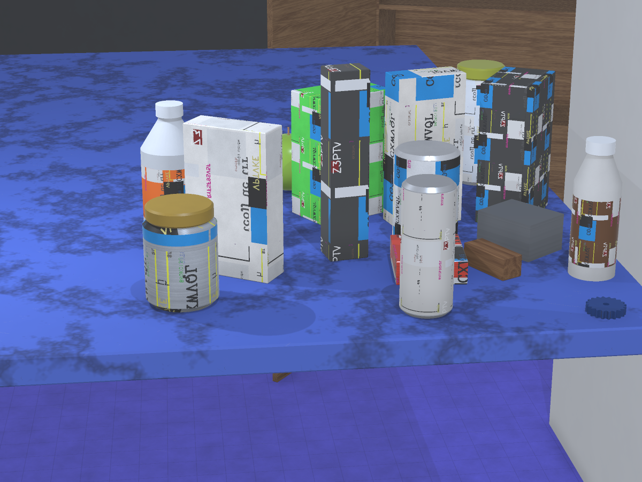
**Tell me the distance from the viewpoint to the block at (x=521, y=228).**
4.7 ft

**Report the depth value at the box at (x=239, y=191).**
4.4 ft

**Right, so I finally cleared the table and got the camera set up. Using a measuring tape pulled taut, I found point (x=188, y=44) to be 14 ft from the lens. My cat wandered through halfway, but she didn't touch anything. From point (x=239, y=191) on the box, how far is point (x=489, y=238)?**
1 ft

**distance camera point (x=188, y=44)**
14 ft

